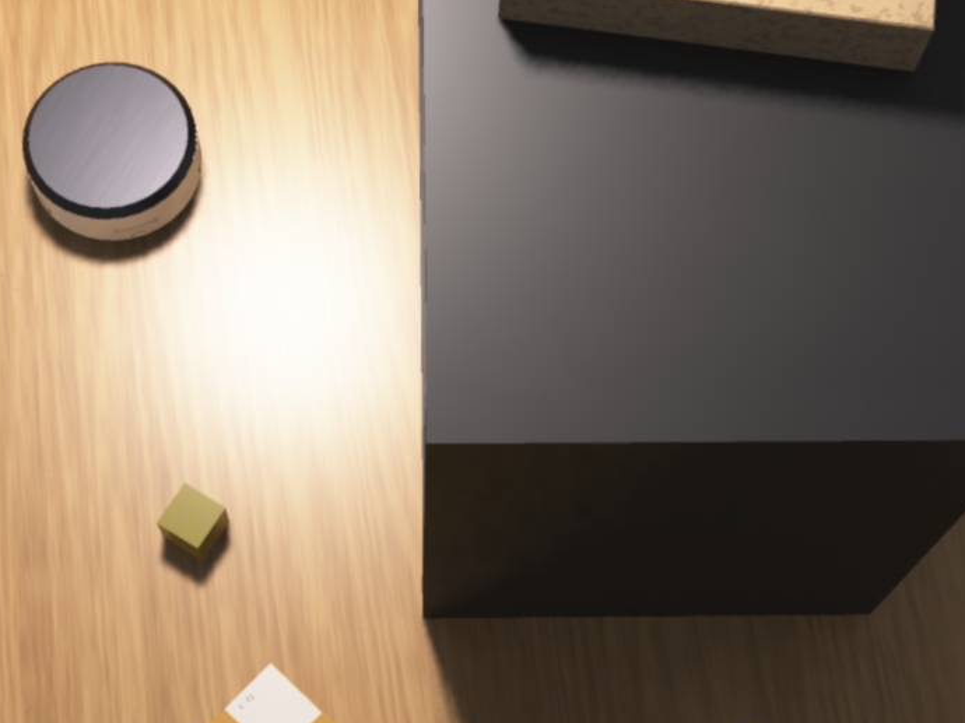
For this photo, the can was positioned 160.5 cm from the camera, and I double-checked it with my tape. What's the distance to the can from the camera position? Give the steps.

Distance from the camera ~ 160.5 cm (given)
There's nothing to calculate: the depth is 160.5 cm.
